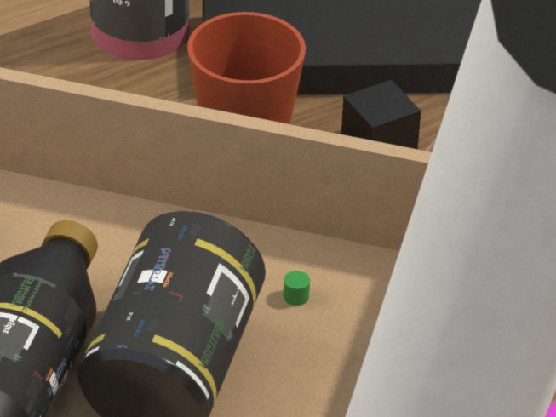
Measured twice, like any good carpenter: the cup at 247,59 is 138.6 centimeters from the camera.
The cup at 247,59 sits 138.6 centimeters from the camera.
